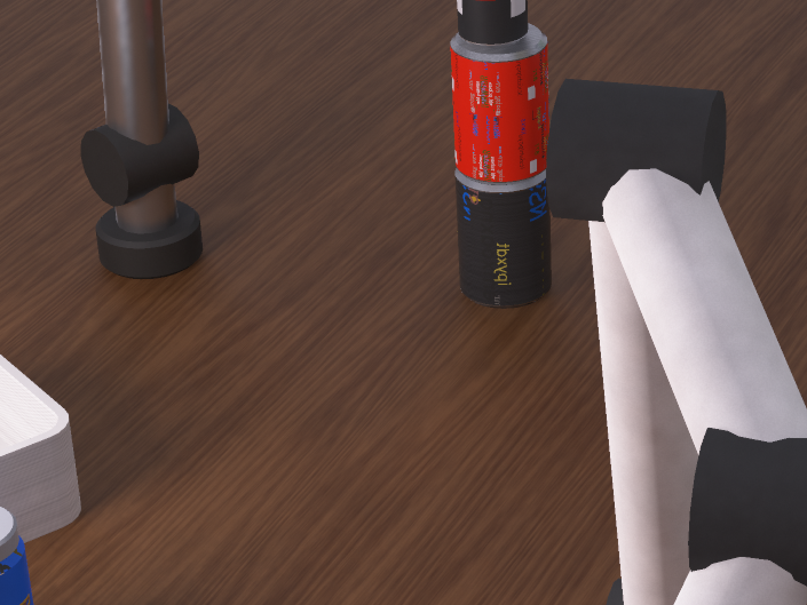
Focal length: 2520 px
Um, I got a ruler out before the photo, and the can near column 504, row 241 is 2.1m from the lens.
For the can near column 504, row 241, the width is 0.08m.
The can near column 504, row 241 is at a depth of 2.1m.
